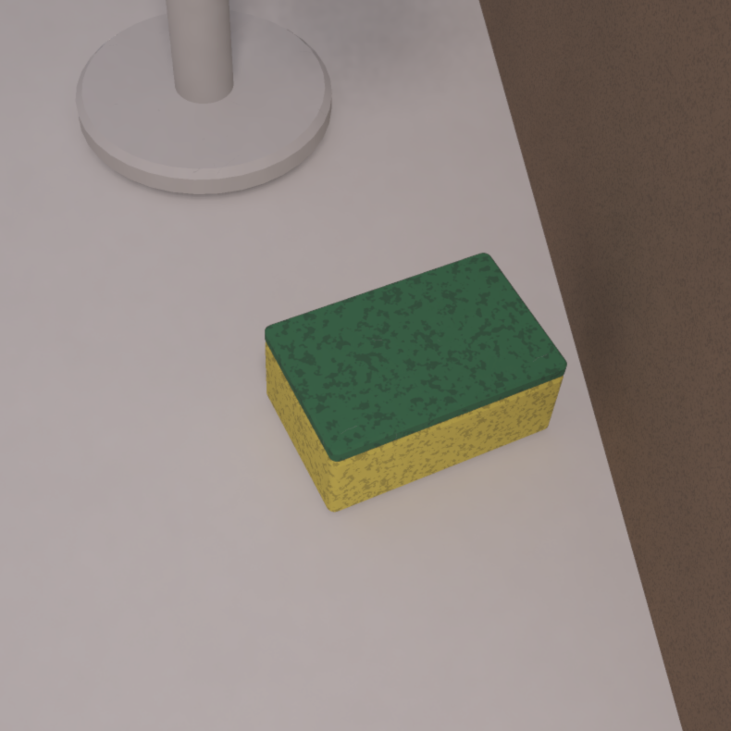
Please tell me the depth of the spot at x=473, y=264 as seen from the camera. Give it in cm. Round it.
Roughly 41cm

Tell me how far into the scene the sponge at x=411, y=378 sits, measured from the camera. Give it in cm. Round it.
Roughly 38cm

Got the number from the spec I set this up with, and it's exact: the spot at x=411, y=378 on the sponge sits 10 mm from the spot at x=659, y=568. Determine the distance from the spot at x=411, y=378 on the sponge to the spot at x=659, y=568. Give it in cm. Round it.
About 10cm, going by the photo. Is 10 mm a typo?

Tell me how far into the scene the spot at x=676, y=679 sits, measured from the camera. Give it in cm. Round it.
Roughly 35cm

